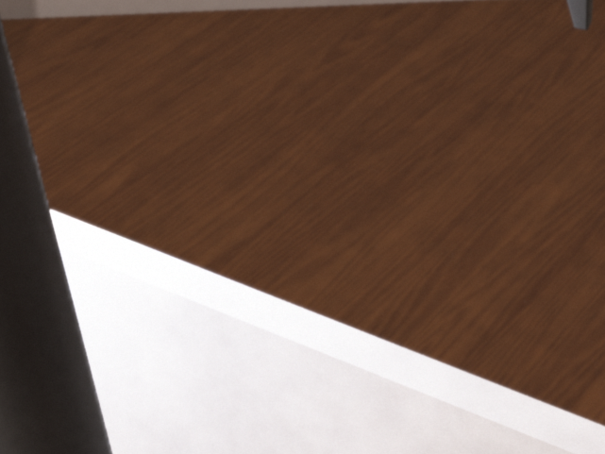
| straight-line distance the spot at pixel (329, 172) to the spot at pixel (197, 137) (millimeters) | 267 |
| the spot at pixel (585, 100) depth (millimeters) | 3215 |
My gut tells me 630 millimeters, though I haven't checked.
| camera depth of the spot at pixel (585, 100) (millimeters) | 3215 |
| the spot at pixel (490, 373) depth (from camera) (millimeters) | 2528 |
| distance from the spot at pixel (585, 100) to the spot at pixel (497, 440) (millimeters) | 2642 |
